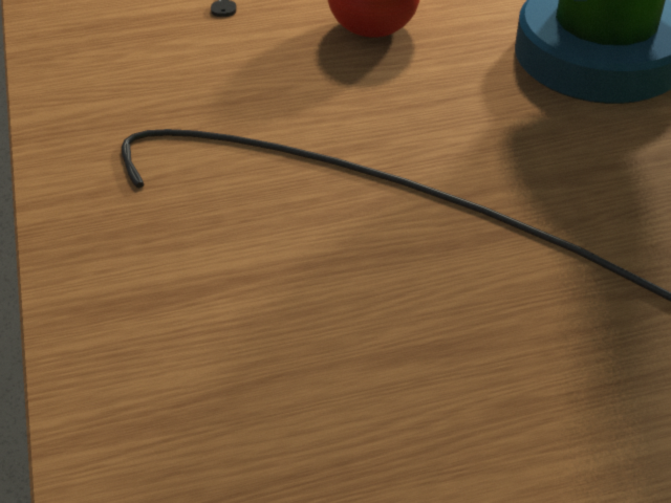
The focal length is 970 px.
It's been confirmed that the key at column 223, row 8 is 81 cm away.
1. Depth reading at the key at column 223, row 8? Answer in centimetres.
Using the given value, 81 cm.
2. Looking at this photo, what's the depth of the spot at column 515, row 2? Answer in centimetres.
The camera is 82.4 cm from the spot at column 515, row 2.
